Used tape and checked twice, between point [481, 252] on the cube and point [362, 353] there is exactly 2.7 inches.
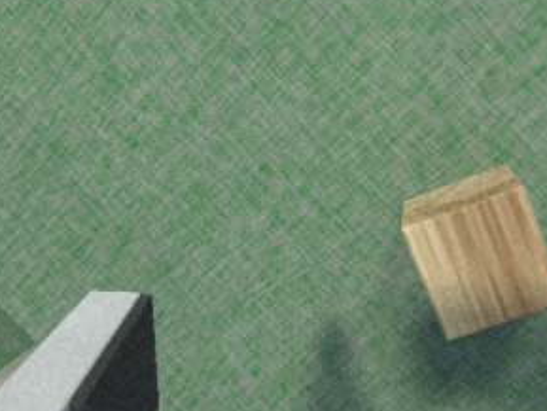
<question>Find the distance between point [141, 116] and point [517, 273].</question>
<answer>5.1 inches</answer>
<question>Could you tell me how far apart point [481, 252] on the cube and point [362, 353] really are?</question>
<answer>2.7 inches</answer>
